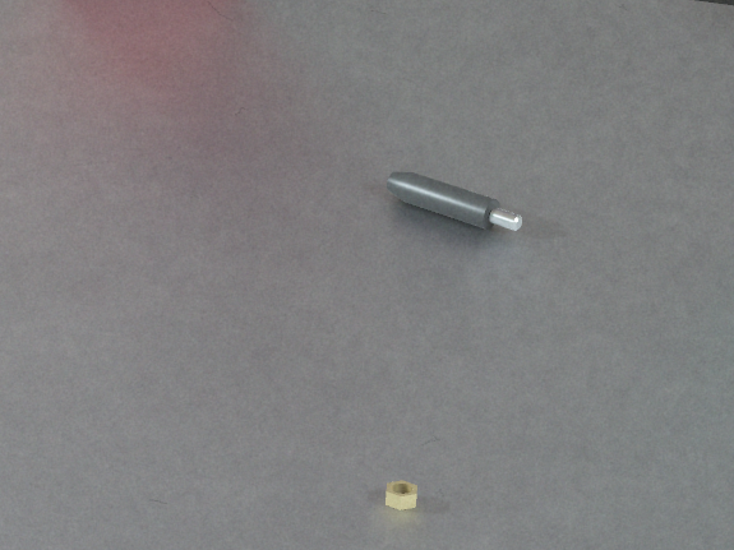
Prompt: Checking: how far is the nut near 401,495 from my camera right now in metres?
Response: approximately 2.32m

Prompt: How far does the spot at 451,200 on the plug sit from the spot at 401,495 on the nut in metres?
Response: approximately 0.21m

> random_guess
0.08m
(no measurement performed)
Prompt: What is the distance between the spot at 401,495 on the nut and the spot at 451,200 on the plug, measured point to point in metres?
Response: approximately 0.21m

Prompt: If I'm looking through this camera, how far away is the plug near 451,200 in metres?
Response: approximately 2.51m

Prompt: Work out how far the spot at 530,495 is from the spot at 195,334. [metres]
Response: approximately 0.15m

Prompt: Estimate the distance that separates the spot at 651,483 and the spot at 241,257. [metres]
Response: approximately 0.2m

